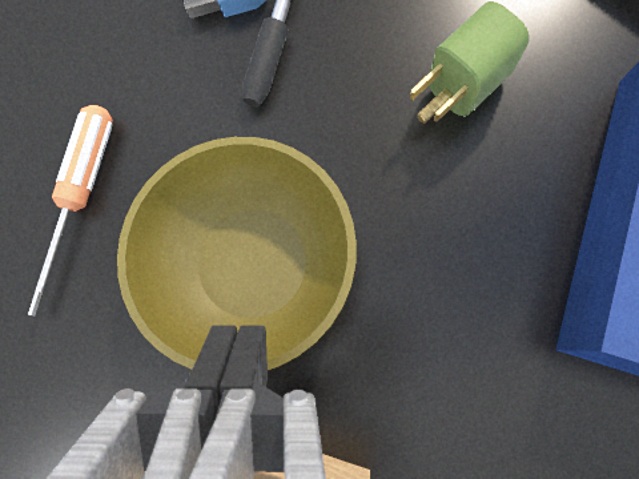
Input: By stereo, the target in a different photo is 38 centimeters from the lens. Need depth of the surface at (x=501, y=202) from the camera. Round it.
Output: 21 centimeters
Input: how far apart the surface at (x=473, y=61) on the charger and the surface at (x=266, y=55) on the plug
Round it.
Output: 9 centimeters
